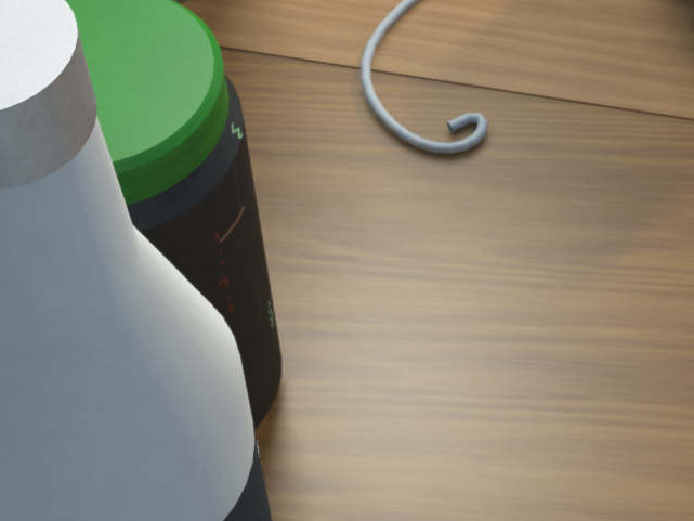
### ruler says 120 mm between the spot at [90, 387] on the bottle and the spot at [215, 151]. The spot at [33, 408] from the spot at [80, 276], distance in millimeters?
31

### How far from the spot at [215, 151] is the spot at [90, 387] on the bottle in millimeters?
120

